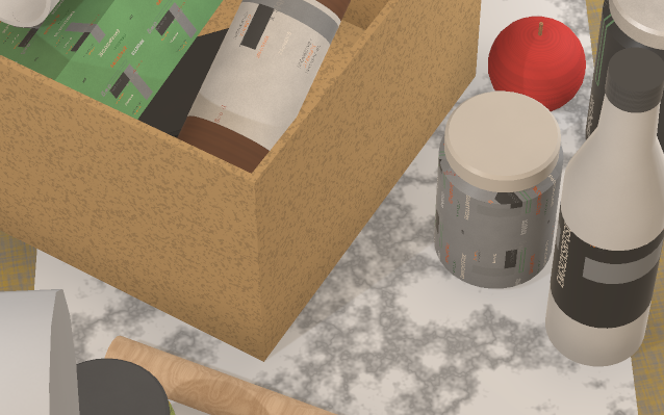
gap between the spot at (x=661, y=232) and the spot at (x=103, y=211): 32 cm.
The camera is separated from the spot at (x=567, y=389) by 127 cm.
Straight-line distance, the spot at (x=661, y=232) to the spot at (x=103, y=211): 32 cm.
